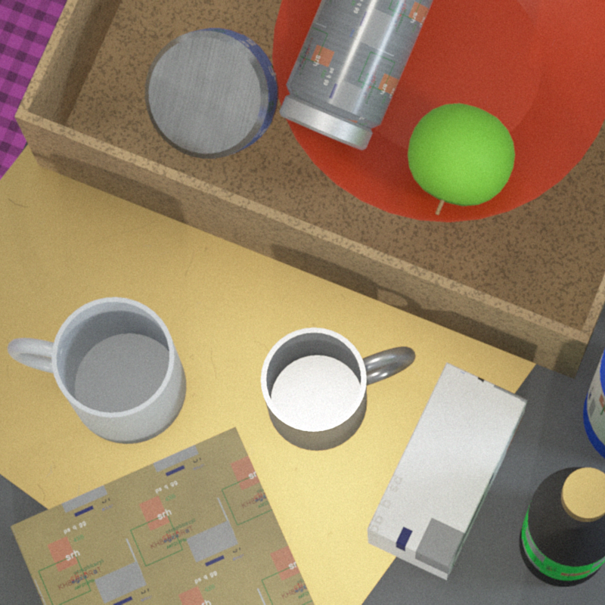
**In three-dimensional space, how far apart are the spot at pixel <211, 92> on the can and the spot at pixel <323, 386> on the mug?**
~0.22 meters

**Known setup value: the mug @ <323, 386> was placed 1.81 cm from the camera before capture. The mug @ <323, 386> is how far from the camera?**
1.81 cm can't be right. It looks like about 1.81 meters.

